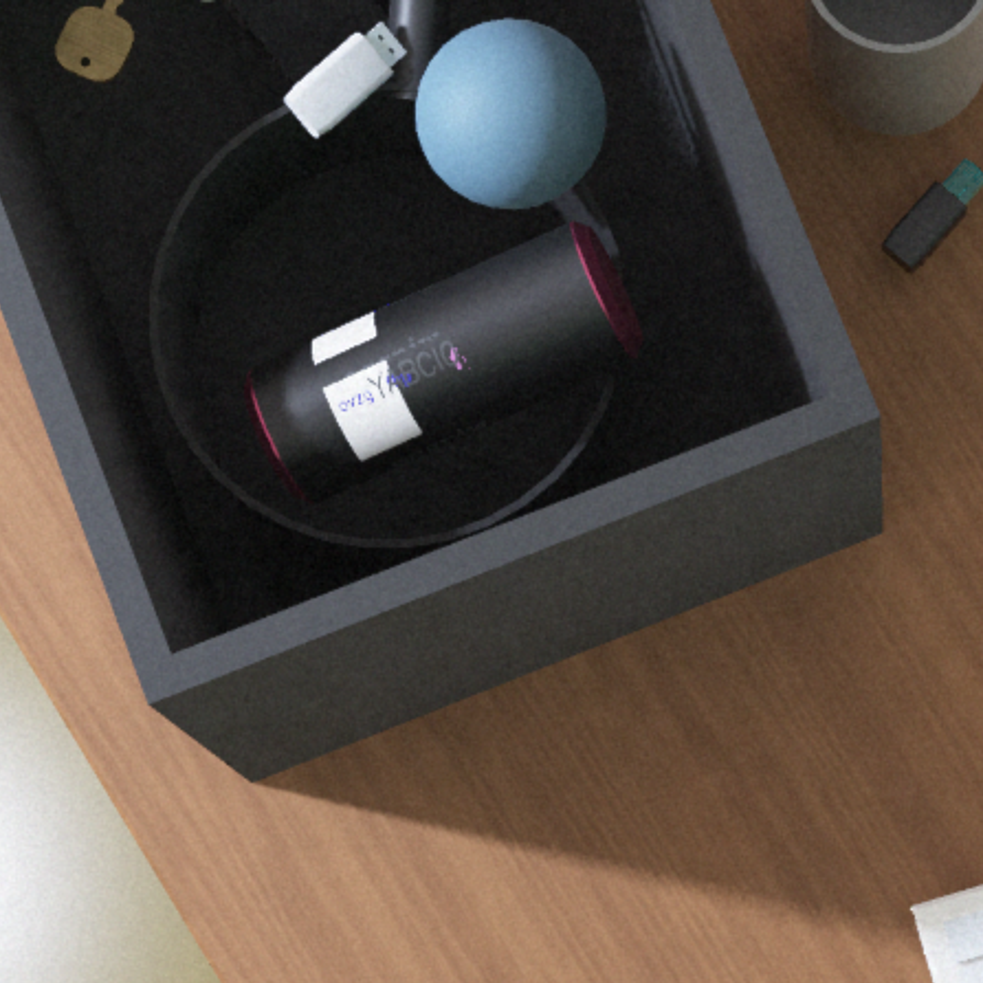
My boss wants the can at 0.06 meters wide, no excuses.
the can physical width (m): 0.05
